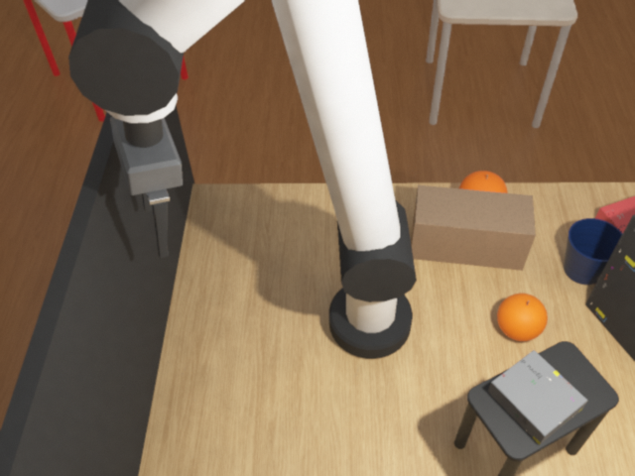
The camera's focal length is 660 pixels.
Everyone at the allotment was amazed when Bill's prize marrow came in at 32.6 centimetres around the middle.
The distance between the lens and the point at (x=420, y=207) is 105.7 centimetres.
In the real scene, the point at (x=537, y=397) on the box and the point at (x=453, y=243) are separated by 35.5 centimetres, point to point.
